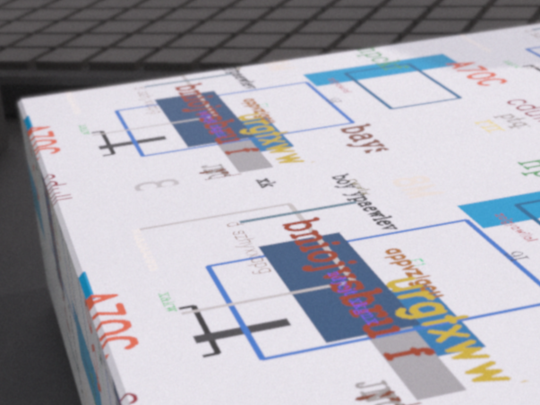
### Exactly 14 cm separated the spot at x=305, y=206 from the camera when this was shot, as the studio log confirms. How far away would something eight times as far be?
It works out to 112 cm.

